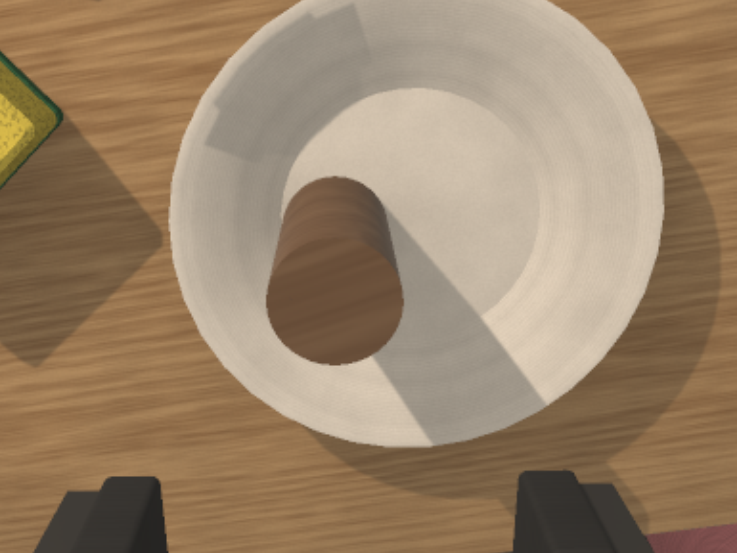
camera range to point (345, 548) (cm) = 32
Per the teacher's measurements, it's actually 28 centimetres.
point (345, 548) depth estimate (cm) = 28
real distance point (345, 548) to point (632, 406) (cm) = 11
